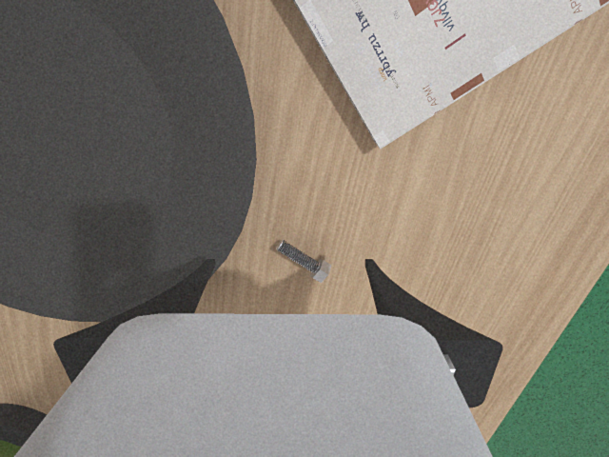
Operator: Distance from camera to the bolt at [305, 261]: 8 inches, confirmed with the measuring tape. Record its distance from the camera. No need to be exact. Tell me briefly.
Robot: 8 inches.
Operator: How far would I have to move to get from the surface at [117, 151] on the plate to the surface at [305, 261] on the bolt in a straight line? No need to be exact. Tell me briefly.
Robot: I get 5 inches.
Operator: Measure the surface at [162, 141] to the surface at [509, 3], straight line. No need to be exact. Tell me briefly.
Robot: It comes to 7 inches.
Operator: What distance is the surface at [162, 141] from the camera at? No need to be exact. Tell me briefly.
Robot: That's 7 inches.
